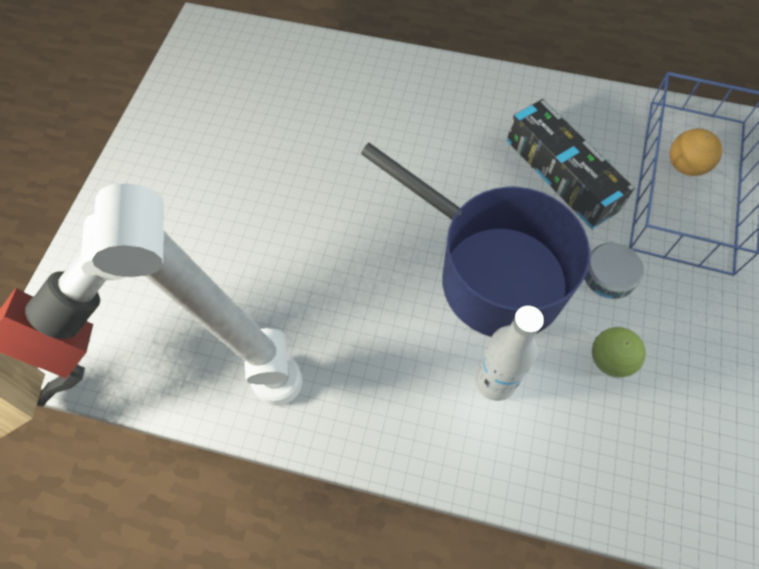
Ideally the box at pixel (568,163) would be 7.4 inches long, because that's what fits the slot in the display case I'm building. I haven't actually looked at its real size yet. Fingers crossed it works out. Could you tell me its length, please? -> Approximately 9 inches
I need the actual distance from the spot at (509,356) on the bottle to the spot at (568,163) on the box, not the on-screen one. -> Approximately 15.5 inches
